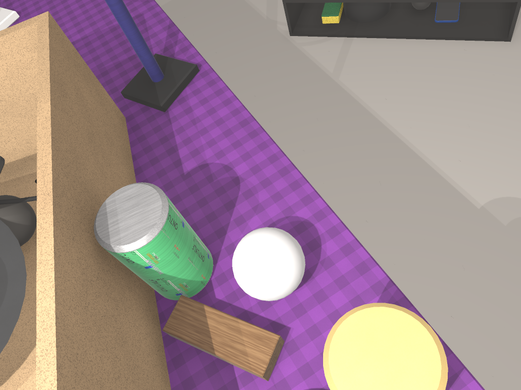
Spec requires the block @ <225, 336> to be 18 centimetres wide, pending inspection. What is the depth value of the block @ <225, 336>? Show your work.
Physical span ~ 3.7 cm
Edge pixels: (215, 356), (233, 316)
Apparent span = sqrt((233 - 215)**2 + (356 - 316)**2) = 44 px
Focal length ~ 440 px
Depth = focal length * physical span / apparent span = 440 * 3.7 / 44 = 37.0 cm
